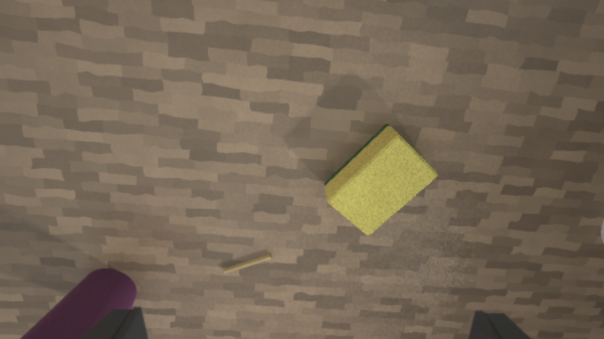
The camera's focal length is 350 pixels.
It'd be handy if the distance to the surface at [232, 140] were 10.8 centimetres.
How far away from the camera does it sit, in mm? 326 mm
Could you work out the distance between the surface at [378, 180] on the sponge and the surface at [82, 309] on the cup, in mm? 292 mm
